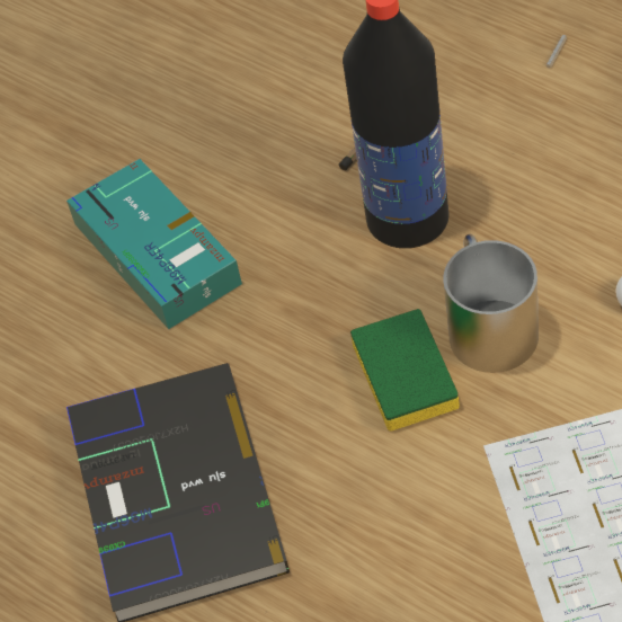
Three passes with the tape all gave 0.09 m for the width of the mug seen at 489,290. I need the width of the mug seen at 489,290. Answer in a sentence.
Edge to edge, the mug seen at 489,290 spans 0.09 m.

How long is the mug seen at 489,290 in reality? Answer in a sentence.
Along its longest axis, the mug seen at 489,290 measures 0.14 m.

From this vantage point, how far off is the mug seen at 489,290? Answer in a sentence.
The mug seen at 489,290 has a depth from the camera of 1.89 m.

